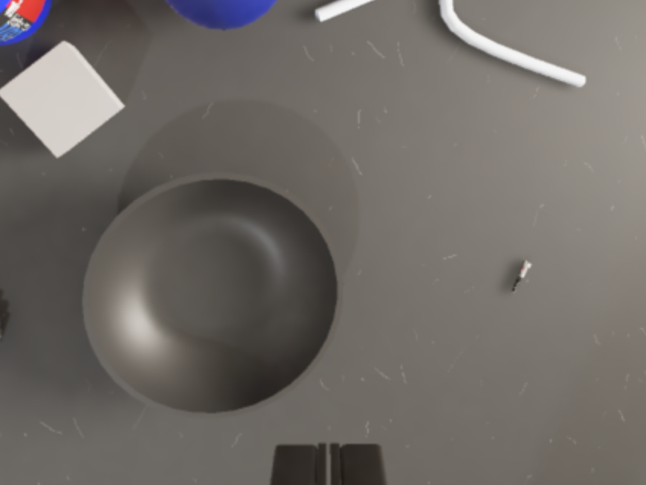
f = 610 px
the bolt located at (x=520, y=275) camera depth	35 centimetres
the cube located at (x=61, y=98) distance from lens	24 centimetres
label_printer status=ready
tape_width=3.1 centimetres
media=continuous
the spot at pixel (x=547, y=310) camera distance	37 centimetres
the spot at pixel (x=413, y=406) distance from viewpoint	36 centimetres
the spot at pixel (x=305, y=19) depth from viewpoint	29 centimetres
